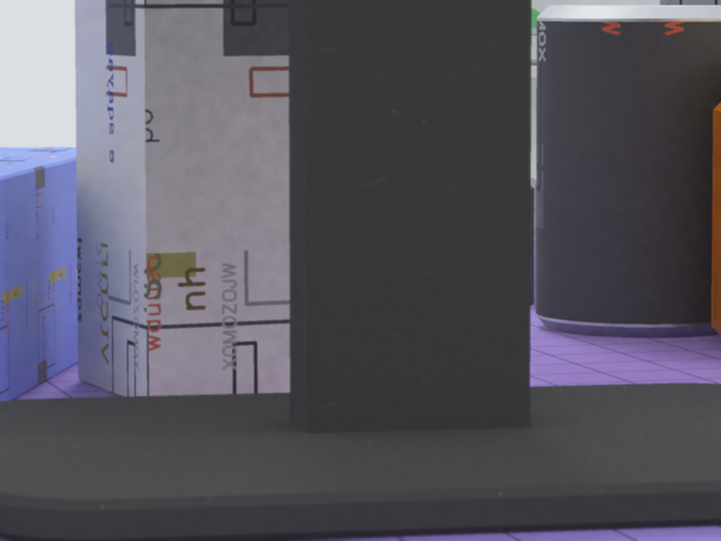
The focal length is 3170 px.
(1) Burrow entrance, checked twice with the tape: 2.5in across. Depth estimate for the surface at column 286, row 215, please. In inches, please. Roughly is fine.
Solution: 35in
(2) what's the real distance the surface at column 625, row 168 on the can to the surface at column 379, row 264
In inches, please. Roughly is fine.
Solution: 12in
